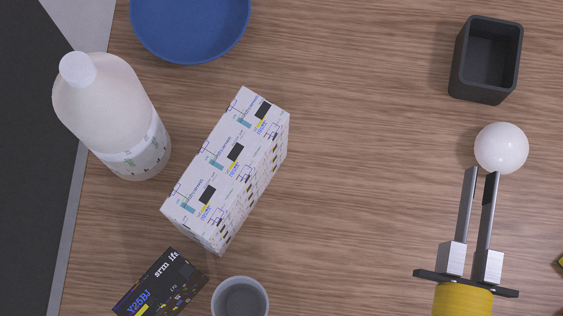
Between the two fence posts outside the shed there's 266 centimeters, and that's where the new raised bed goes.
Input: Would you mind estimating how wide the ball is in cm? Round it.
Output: 7
